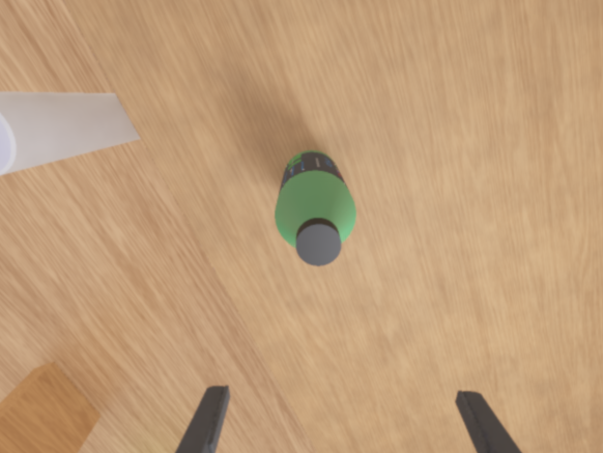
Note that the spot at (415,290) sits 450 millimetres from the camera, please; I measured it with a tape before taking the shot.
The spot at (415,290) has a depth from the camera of 450 millimetres.
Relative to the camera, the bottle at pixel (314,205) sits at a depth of 236 millimetres.
